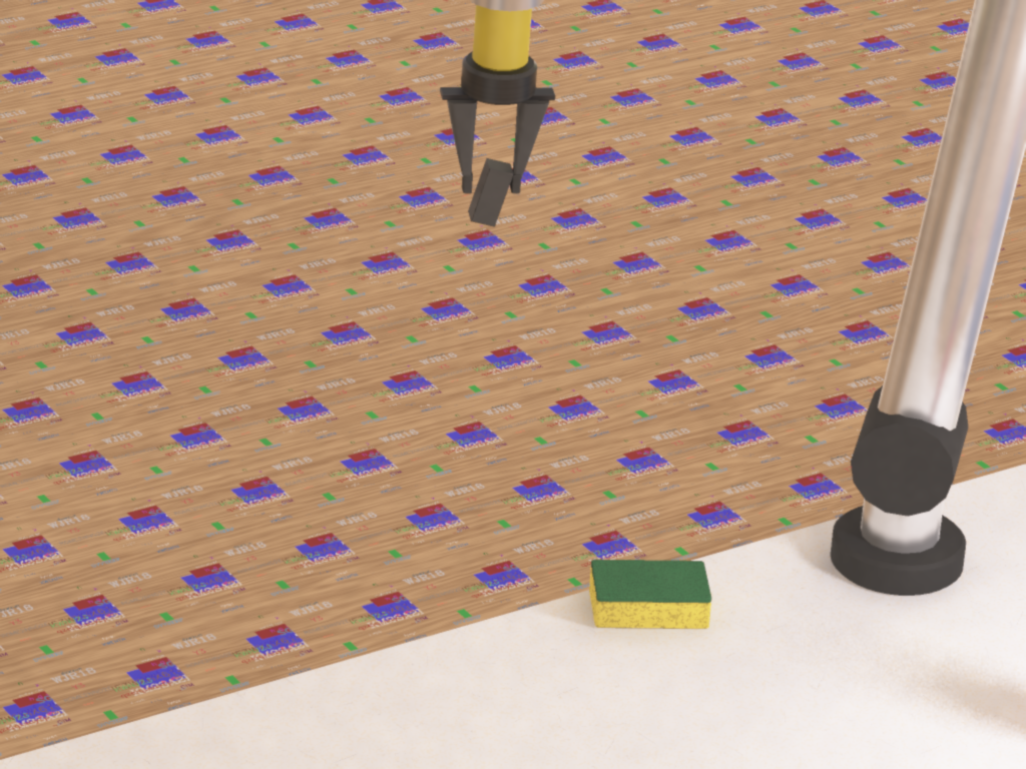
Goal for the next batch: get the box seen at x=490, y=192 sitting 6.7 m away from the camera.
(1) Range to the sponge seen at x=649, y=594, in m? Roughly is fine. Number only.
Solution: 4
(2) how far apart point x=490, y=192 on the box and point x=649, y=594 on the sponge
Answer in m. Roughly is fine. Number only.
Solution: 0.4
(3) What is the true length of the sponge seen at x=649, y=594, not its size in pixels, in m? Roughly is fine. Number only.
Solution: 0.1
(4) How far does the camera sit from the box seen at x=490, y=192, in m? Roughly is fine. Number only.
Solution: 4
